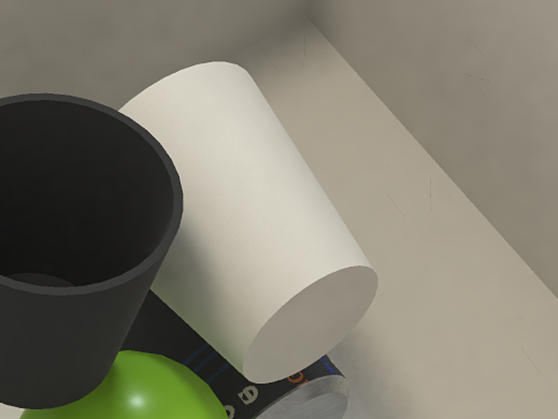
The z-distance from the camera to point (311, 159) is 887 mm.
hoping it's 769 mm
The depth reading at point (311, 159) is 887 mm.
